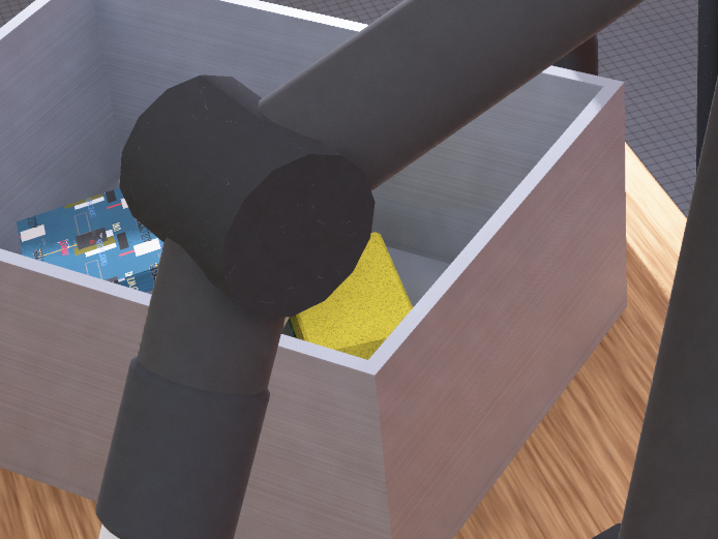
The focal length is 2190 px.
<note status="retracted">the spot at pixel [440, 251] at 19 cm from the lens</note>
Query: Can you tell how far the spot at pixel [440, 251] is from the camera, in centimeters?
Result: In camera coordinates, the spot at pixel [440, 251] has a depth of 146 cm.
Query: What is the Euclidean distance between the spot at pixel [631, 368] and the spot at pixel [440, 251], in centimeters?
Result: The vector from the spot at pixel [631, 368] to the spot at pixel [440, 251] has a length of 17 cm.
